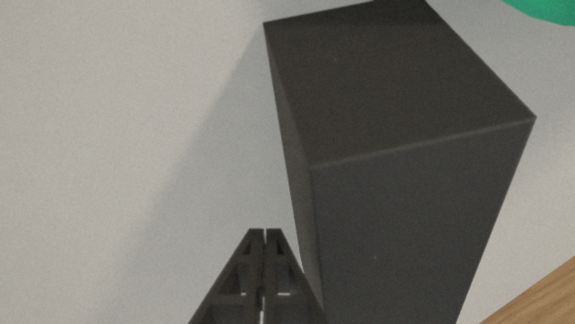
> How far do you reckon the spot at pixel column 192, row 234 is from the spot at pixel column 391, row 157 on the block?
Around 14.6 centimetres.
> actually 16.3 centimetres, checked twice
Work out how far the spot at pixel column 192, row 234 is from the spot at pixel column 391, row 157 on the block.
That's given as 16.3 centimetres.
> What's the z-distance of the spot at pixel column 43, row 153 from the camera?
The camera is 18.9 centimetres from the spot at pixel column 43, row 153.
